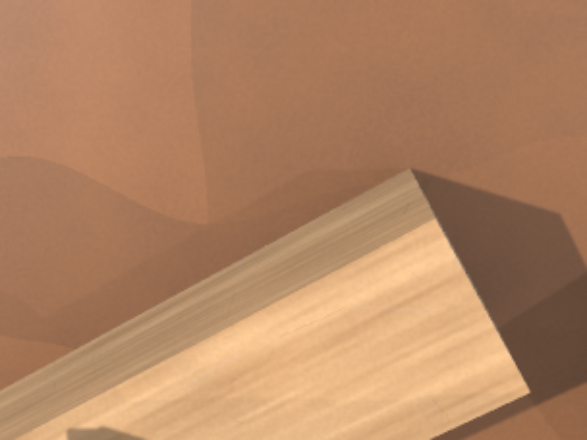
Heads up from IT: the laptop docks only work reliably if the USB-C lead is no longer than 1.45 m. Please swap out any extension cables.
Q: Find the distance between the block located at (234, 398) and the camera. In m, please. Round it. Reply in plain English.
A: Its depth is about 0.14 m.
